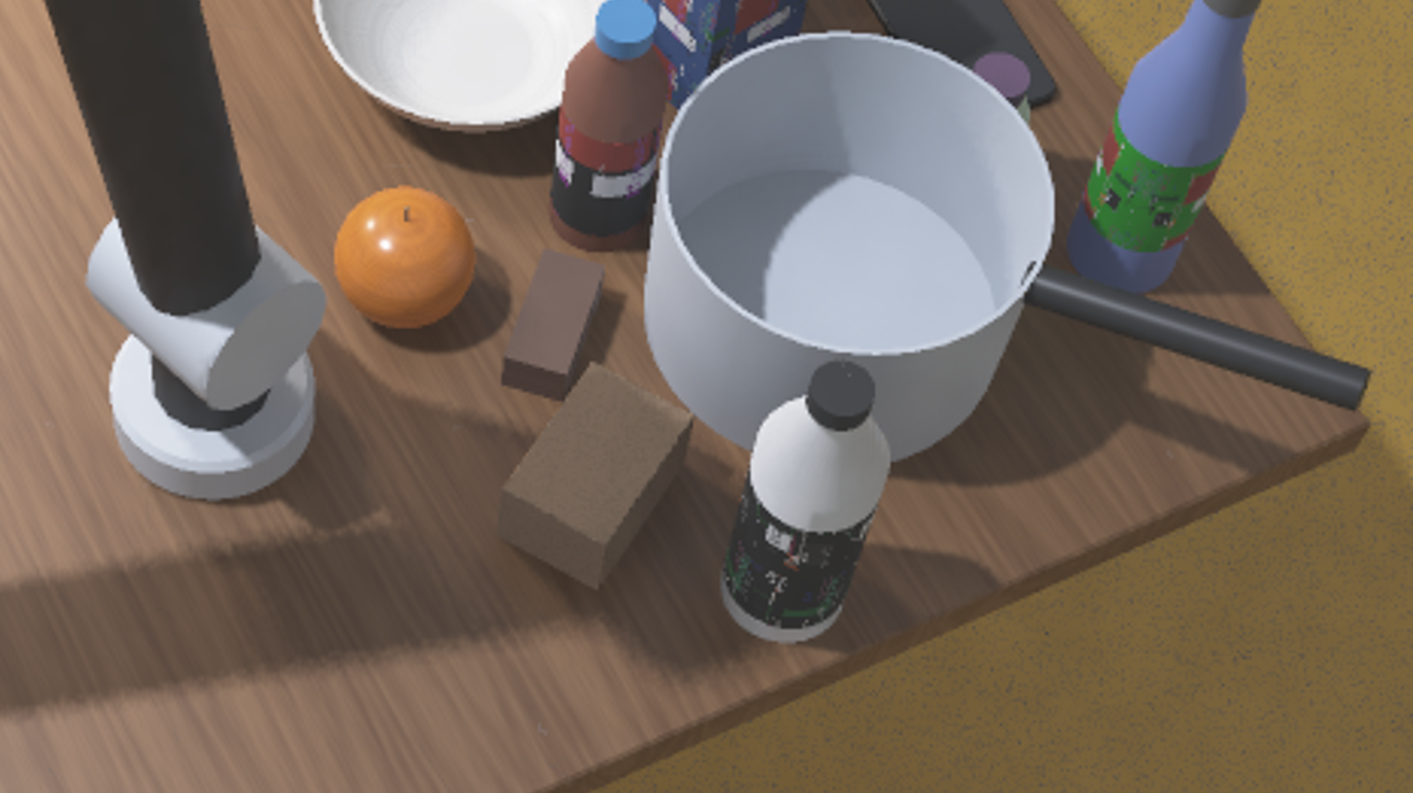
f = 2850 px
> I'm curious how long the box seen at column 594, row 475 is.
0.1 meters
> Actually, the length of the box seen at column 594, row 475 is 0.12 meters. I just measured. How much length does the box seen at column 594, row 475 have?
0.12 meters
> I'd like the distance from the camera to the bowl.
1.94 meters
